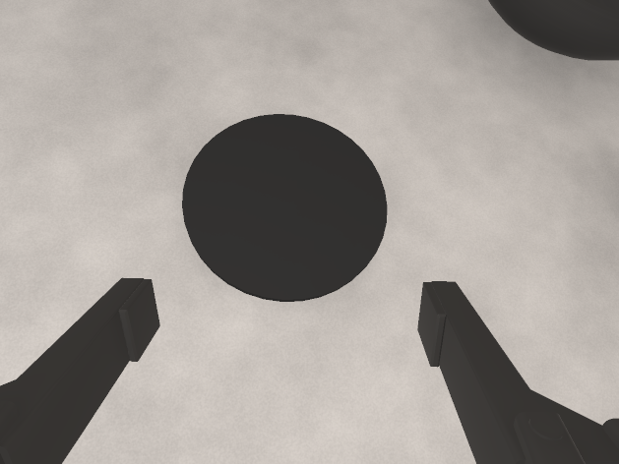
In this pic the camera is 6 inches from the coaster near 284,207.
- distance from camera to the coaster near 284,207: 6 inches
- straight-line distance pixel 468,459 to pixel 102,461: 5 inches
